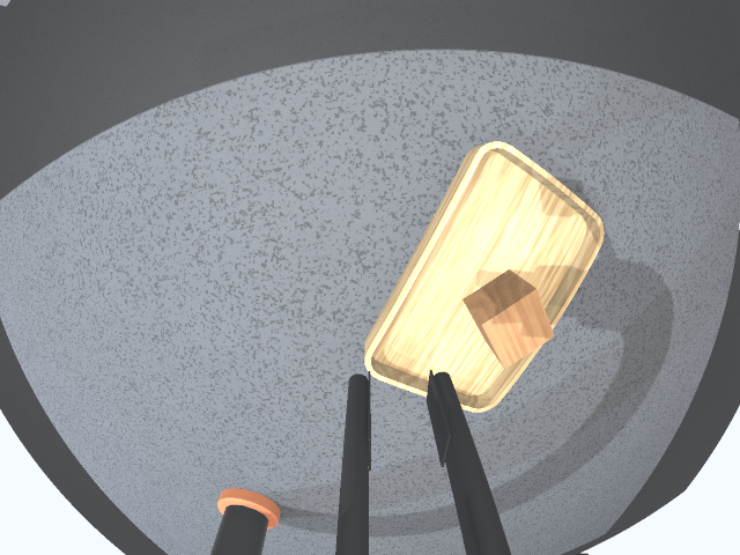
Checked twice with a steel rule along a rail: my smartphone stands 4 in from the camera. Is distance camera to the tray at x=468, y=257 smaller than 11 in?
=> Yes
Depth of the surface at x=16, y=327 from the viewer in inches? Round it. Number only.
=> 10
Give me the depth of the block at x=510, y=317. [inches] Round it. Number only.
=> 8
